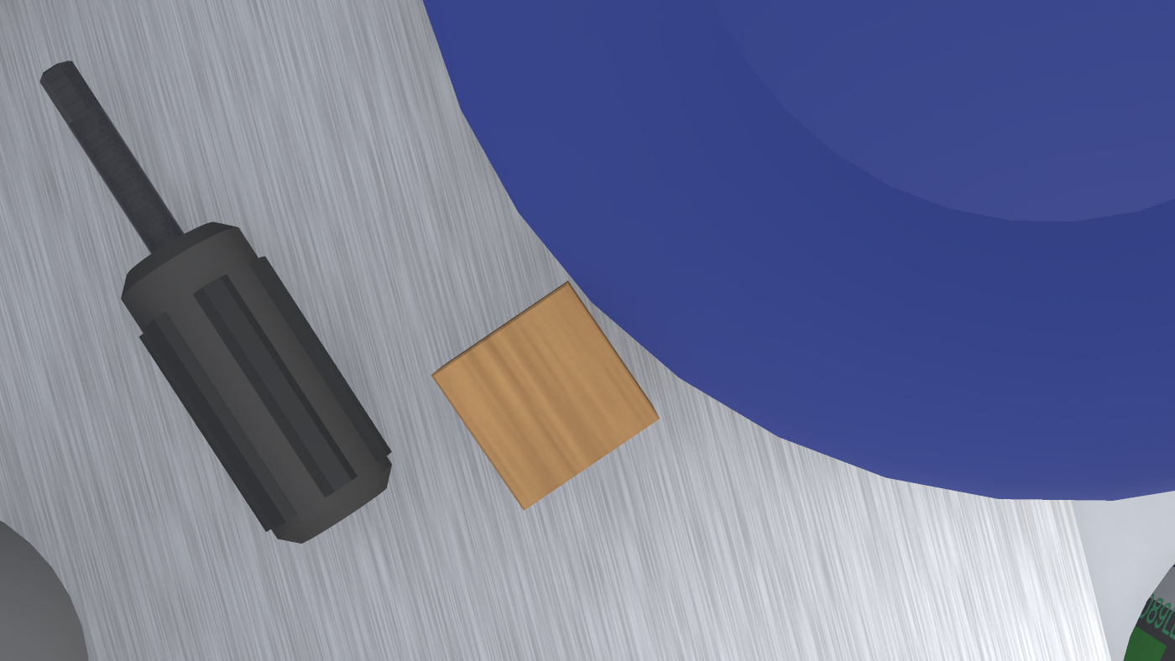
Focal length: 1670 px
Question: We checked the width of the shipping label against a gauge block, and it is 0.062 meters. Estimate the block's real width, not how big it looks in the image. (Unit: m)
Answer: 0.028

